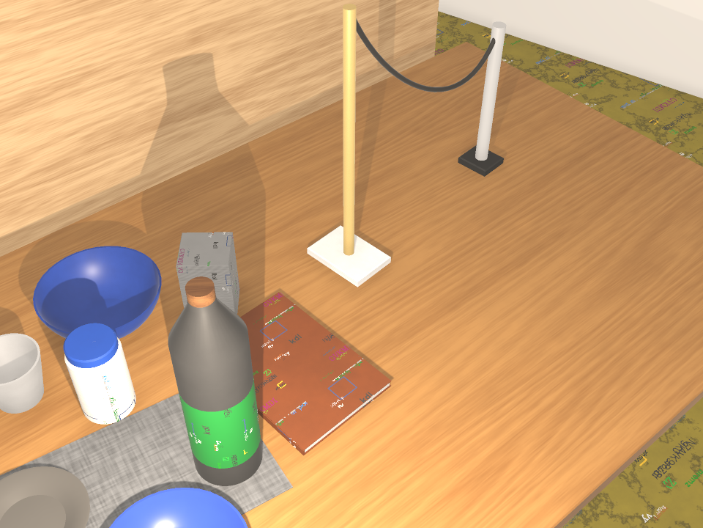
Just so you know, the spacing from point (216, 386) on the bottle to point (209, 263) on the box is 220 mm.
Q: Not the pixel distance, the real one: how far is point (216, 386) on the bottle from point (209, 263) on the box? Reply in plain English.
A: From point (216, 386) on the bottle to point (209, 263) on the box it is 220 mm.
